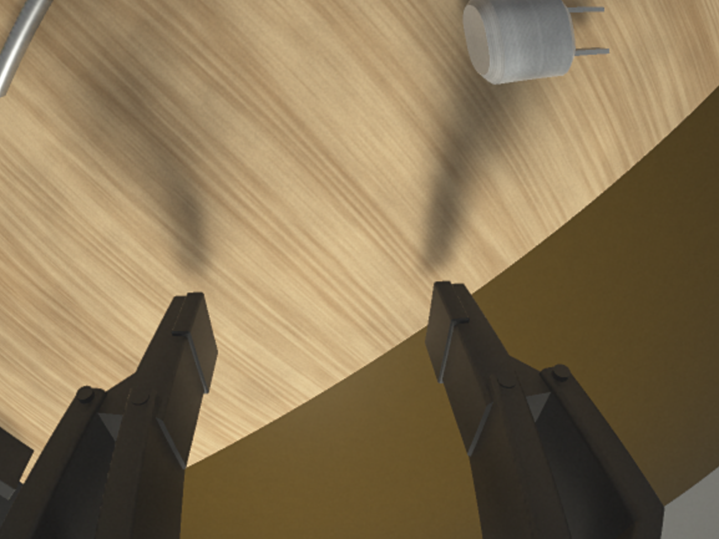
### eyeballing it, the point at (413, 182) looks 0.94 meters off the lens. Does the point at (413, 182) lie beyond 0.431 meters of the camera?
nope

